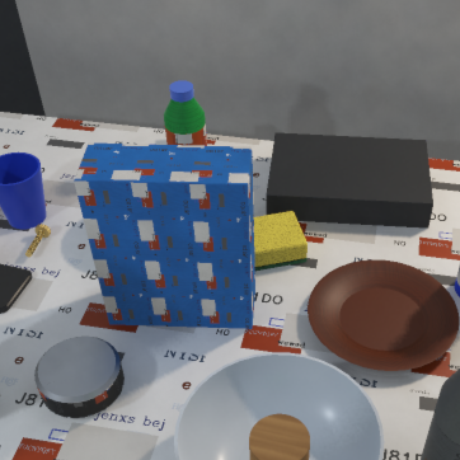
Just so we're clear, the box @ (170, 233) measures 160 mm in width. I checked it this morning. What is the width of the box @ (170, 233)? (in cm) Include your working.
True span = 16.0 cm, as given
No estimate is needed, so the answer is 16.0 cm.
